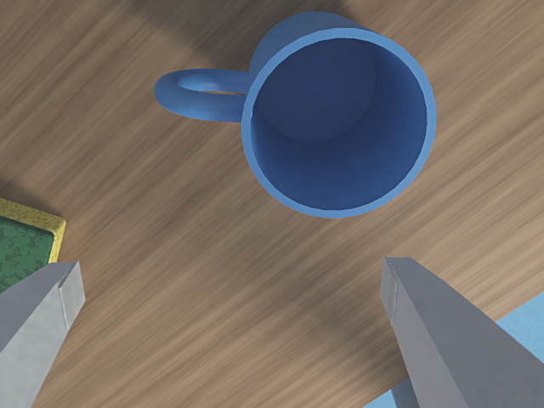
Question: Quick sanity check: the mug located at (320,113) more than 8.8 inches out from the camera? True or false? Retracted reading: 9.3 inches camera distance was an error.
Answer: True.

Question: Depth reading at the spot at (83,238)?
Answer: 11.6 inches.

